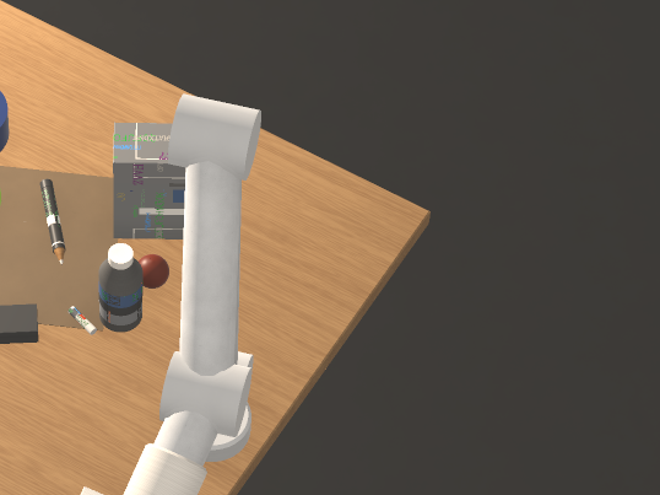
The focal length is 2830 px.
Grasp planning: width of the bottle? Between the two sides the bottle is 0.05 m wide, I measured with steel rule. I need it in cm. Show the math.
Physical size = 5.0 cm, as given
Answer: 5.0 cm
